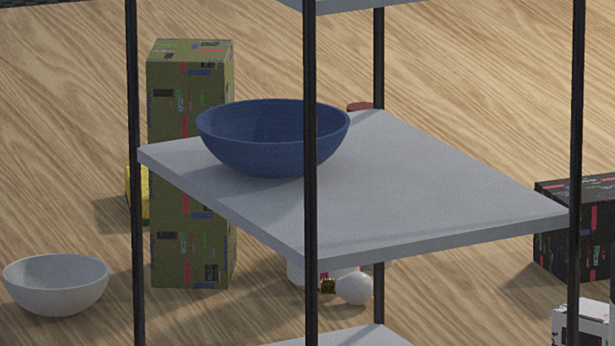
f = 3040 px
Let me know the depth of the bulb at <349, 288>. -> 256 centimetres.
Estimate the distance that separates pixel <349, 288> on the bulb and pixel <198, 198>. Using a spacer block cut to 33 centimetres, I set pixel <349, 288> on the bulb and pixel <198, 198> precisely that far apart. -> 33 centimetres.
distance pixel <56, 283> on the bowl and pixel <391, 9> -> 98 centimetres.
